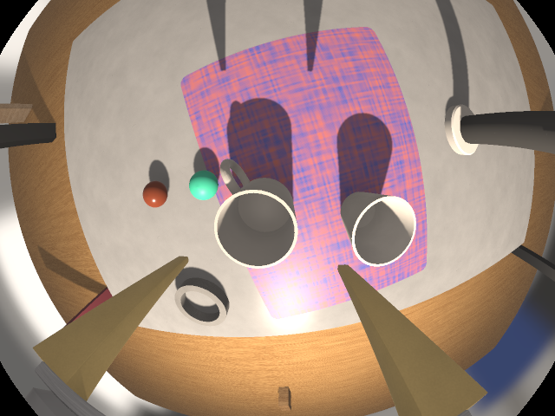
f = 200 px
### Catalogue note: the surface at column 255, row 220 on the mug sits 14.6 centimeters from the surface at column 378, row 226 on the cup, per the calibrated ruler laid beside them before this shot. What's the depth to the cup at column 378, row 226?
Roughly 21 centimeters.

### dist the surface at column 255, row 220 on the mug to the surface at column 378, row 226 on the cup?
14.6 centimeters.

